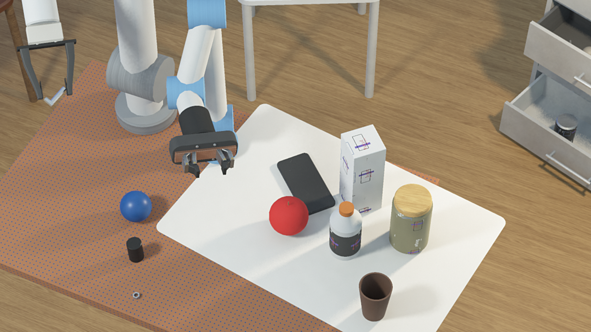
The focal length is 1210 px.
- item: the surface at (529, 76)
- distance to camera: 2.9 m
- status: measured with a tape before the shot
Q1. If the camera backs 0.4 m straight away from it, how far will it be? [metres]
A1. 3.3 m

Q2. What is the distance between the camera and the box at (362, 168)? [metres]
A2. About 1.77 m

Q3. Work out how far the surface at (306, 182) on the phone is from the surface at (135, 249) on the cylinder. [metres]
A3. About 0.29 m

